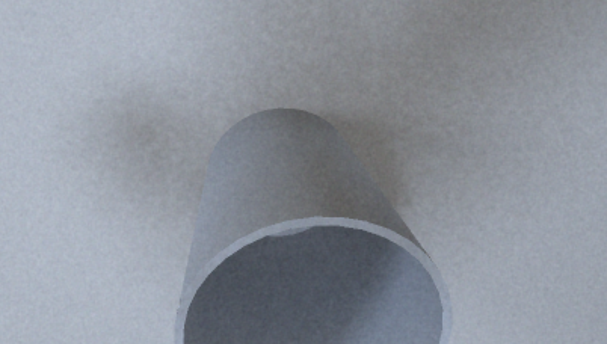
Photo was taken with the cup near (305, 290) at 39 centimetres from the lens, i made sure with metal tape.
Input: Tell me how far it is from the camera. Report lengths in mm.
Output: 390
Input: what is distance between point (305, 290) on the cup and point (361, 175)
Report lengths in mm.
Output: 78
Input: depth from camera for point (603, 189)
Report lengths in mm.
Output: 438
